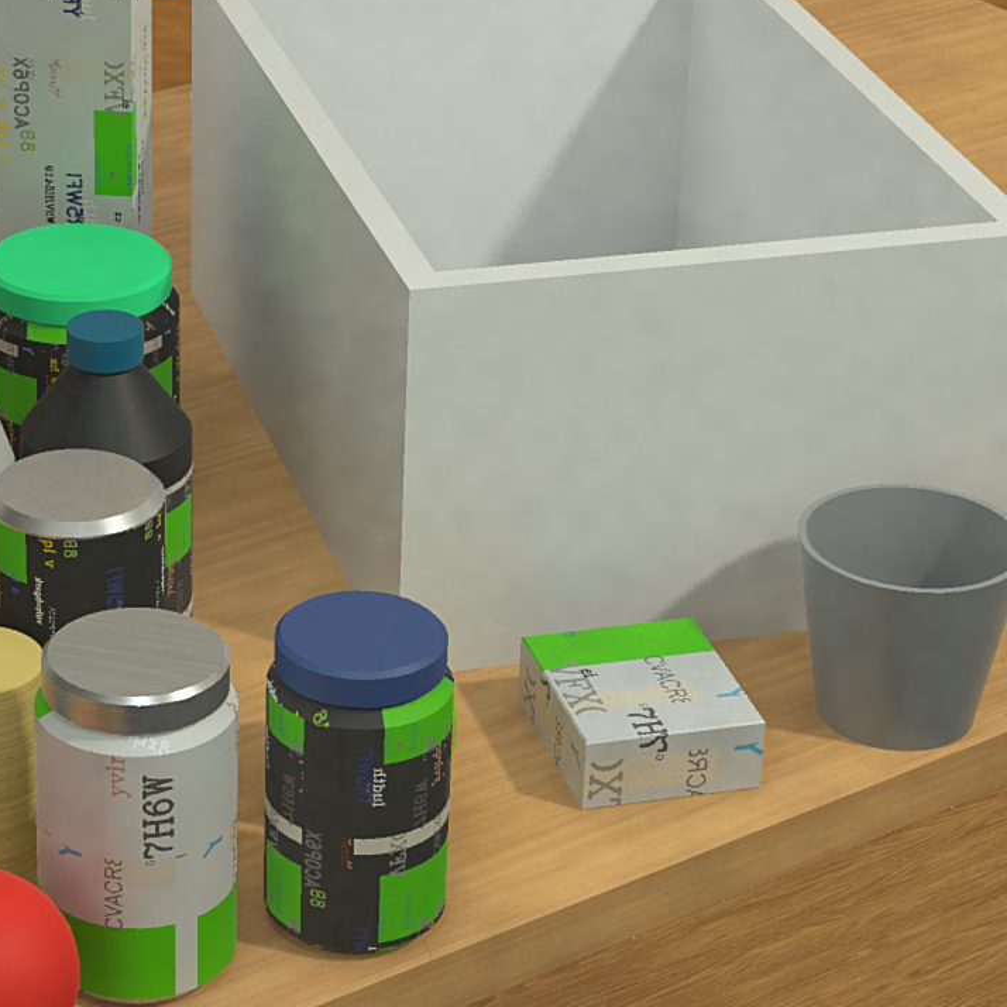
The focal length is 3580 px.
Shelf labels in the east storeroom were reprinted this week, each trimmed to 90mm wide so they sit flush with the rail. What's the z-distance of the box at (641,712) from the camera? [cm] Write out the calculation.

True span ≈ 8.5 cm
Edge pixels: (534, 725), (749, 699)
Span in the image = √((749 - 534)² + (725 - 699)²) = 217 px
Depth = focal length × true span / span in the image = 3580 × 8.5 / 217 = 140.2 cm
